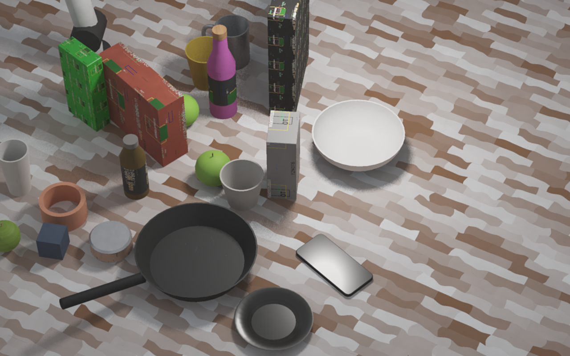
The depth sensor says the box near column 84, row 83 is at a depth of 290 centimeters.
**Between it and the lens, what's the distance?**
290 centimeters, going by the figure you gave.

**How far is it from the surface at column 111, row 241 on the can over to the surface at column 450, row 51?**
It comes to 92 centimeters.

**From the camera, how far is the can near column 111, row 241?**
Depth: 274 centimeters.

